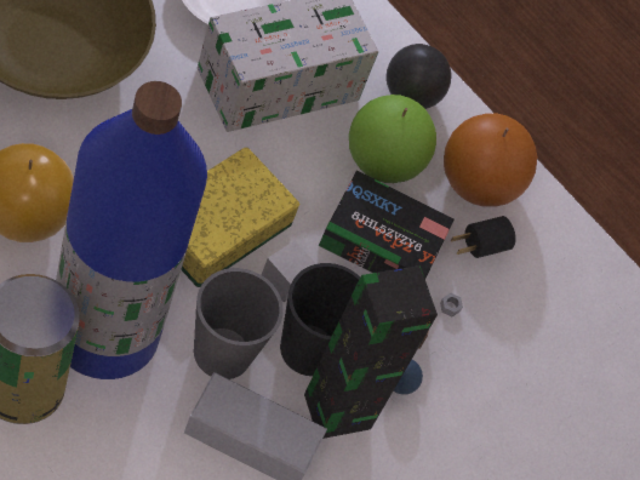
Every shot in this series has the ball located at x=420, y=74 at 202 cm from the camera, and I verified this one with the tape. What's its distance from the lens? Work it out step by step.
Distance = 202.0 cm, as given
No estimate is needed, so the answer is 202.0 cm.
